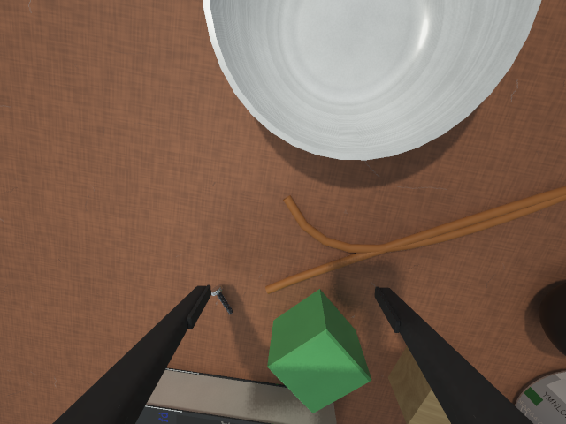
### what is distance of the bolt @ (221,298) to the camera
183 mm

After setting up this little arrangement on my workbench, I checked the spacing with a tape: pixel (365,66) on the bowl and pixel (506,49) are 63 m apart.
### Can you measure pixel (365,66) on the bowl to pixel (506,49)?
About 63 mm, going by the photo. Is 63 m a typo?

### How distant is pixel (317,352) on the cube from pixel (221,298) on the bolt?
79 mm

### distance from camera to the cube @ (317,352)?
144 mm

